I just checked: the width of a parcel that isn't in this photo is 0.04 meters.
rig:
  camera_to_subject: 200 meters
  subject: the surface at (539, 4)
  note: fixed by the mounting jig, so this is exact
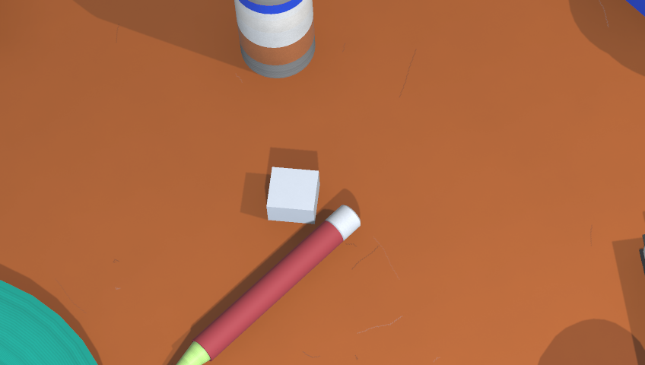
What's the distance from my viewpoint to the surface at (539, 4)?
Roughly 1.32 meters. The 200 meters figure must have the wrong number or unit.
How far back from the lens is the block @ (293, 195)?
About 1.25 meters from the camera.
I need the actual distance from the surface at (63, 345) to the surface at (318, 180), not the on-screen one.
~0.17 meters
